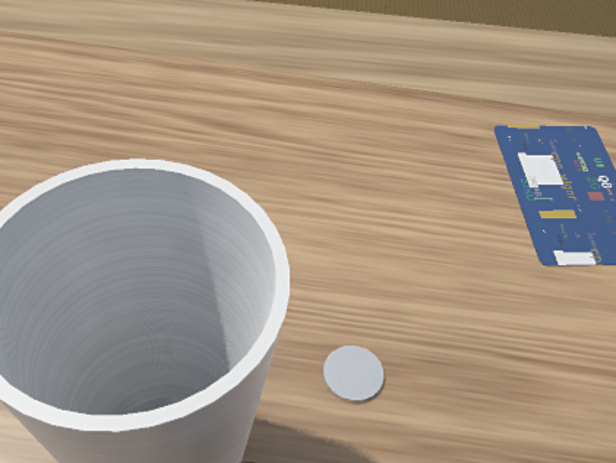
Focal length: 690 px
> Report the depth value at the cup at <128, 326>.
About 205 mm.
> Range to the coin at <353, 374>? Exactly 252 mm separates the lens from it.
252 mm.
